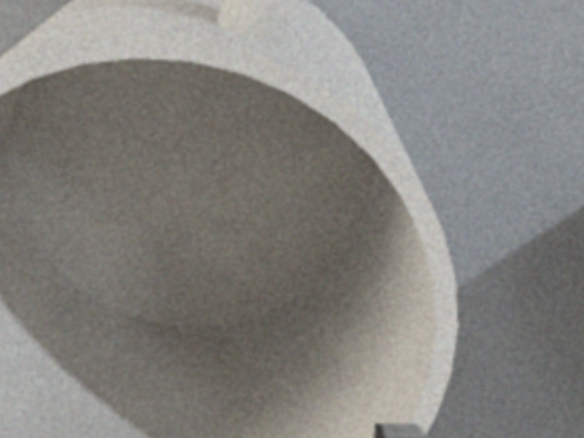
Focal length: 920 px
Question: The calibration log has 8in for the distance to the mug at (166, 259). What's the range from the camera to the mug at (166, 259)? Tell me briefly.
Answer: The camera is 8in from the mug at (166, 259).

